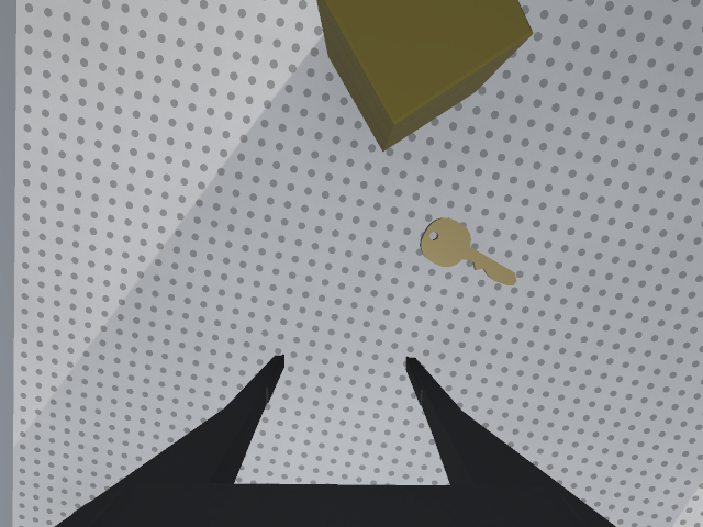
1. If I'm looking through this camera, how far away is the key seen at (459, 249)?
13.6 cm
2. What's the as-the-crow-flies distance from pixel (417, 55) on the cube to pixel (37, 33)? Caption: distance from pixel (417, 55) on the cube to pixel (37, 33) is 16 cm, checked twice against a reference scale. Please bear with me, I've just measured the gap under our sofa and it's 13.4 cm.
16 cm
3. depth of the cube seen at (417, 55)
8.2 cm
